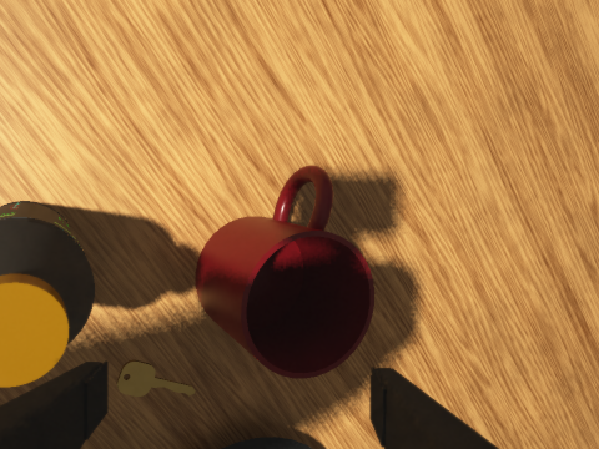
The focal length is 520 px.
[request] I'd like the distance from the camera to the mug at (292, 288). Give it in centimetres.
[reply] 36.5 cm
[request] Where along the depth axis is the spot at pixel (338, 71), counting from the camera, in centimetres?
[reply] 36.8 cm
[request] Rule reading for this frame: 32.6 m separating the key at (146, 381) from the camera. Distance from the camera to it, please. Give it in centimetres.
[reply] 32.6 m can't be right. It looks like about 32.6 cm.
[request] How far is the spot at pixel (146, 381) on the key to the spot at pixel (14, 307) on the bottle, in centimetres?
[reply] 20.1 cm
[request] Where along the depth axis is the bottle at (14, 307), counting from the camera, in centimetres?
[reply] 14.1 cm
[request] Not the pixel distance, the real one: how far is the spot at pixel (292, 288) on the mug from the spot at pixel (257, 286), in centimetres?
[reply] 2.7 cm
